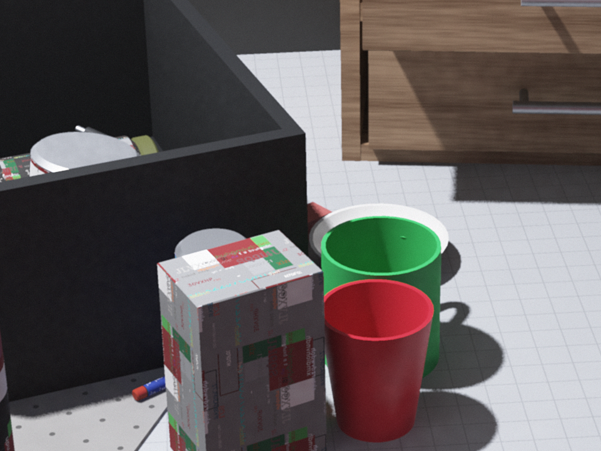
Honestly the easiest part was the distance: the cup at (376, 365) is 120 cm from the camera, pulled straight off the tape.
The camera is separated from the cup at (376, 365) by 120 cm.
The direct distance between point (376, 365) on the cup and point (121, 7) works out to 52 cm.
